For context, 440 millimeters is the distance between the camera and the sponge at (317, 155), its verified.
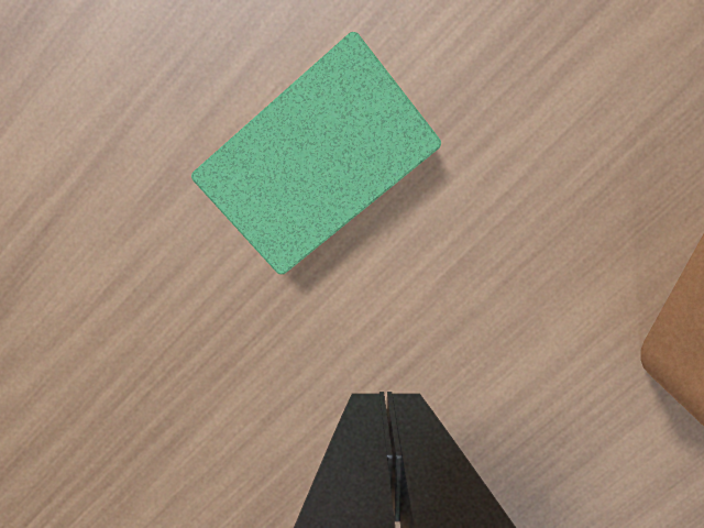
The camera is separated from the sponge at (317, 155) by 440 millimeters.
